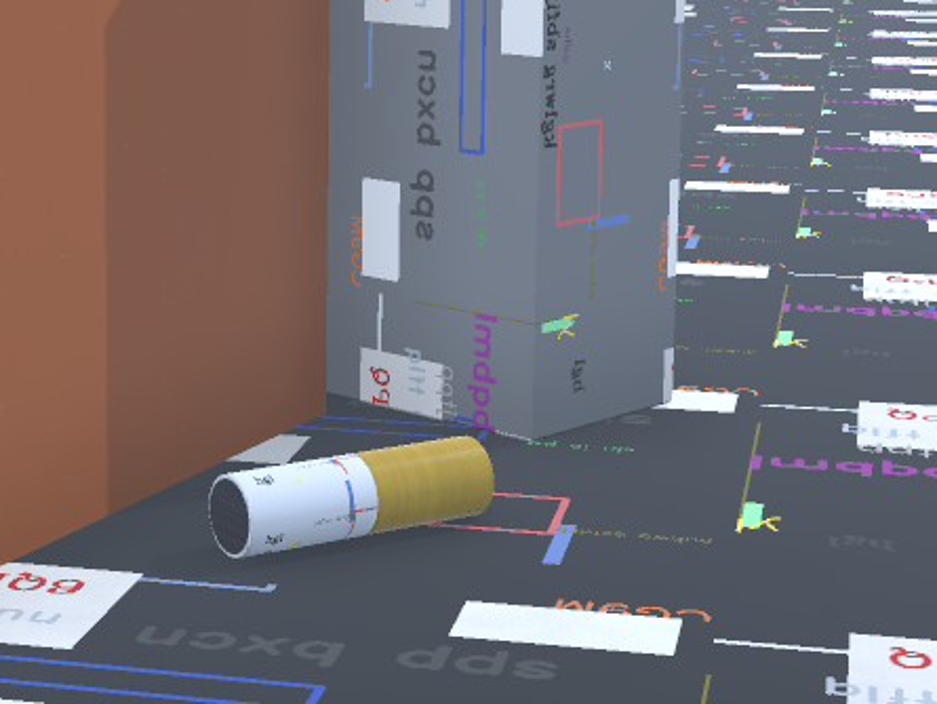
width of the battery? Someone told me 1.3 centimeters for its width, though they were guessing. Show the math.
Depth: about 53.4 cm
Edges: (344, 456), (357, 535)
Apparent span = sqrt((357 - 344)^2 + (535 - 456)^2) = 80 px
Focal length: about 2420 px
Real span = depth * apparent span / focal length = 53.4 * 80 / 2420 = 1.8 cm
